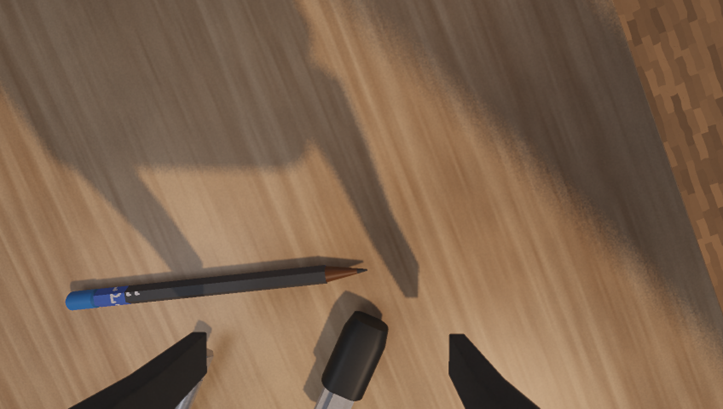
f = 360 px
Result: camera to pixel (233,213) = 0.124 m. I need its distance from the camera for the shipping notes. 0.124 m from the camera.
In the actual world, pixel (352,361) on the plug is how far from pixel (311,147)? I get 0.071 m.
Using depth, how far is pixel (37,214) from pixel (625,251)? It comes to 0.202 m.
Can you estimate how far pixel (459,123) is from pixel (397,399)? I get 0.098 m.
